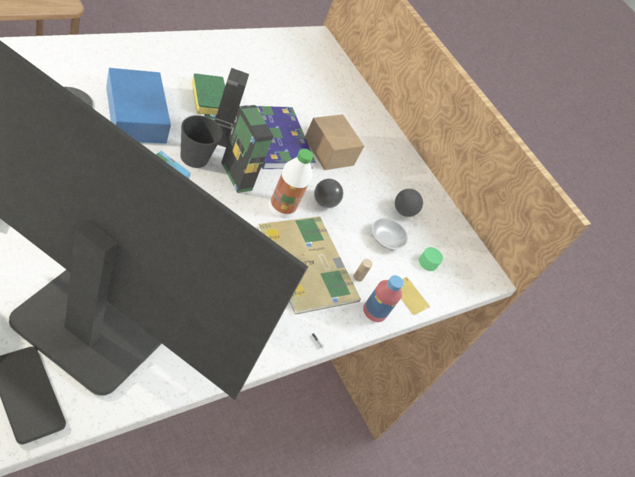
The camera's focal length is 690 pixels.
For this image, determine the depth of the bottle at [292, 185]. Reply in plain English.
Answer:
Roughly 56.4 inches from the viewpoint.
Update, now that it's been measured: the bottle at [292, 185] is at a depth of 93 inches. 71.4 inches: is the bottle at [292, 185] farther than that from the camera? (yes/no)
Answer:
yes
